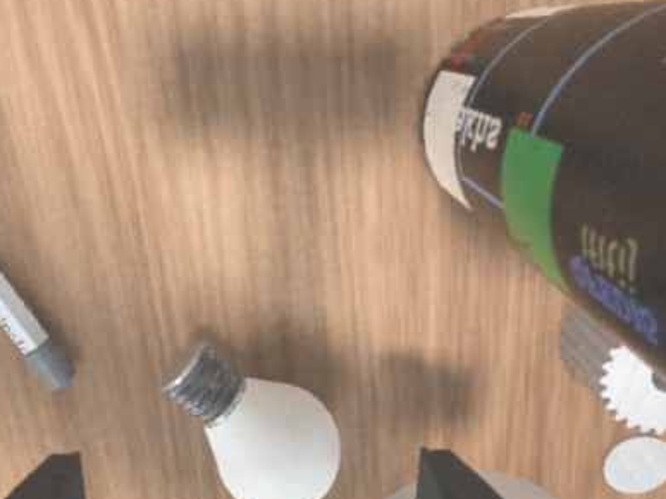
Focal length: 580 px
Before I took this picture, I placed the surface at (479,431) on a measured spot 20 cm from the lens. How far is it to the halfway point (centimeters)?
That comes to 10 cm.
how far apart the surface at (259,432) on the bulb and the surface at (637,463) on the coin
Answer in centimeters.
Straight line: 12.8 cm.
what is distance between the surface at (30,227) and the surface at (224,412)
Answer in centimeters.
Straight line: 7.7 cm.
